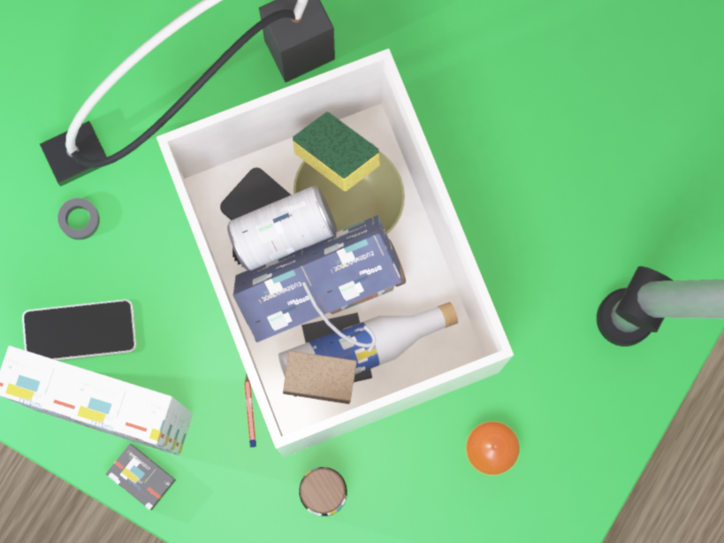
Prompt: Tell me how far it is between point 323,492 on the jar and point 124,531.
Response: From point 323,492 on the jar to point 124,531 it is 0.78 metres.

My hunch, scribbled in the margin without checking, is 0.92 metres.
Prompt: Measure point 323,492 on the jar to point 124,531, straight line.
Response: The segment joining point 323,492 on the jar and point 124,531 has a length of 0.78 metres.

